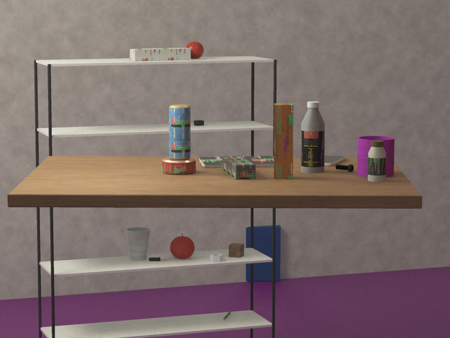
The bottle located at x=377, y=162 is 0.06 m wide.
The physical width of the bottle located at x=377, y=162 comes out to 0.06 m.
